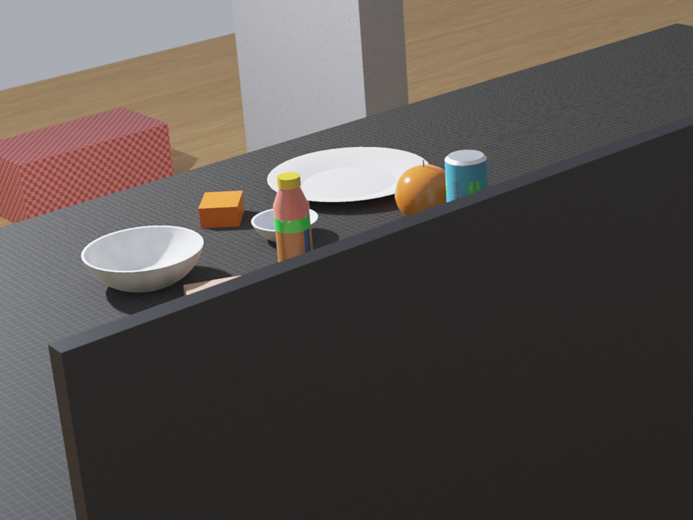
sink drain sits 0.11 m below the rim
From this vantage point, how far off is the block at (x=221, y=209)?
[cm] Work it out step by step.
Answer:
True size ≈ 6.4 cm
Edge pixels: (198, 210), (243, 208)
Apparent size = √((243 − 198)² + (210 − 208)²) = 45 px
Focal length ≈ 1480 px
Depth = focal length × true size / apparent size = 1480 × 6.4 / 45 = 210.5 cm
